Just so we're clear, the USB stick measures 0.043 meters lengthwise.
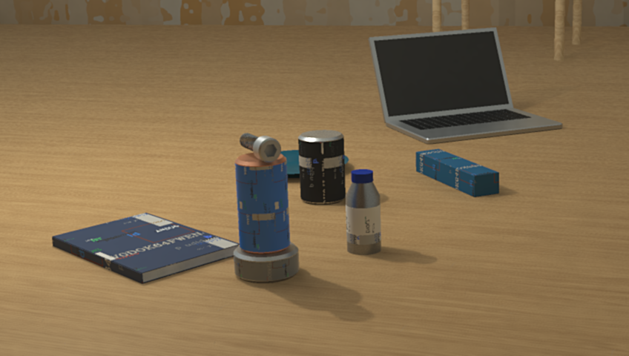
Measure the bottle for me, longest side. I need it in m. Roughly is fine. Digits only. 0.1
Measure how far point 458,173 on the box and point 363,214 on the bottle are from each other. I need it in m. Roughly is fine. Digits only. 0.4
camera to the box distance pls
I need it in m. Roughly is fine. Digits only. 1.7
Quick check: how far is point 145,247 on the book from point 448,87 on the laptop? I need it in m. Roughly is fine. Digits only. 1.1
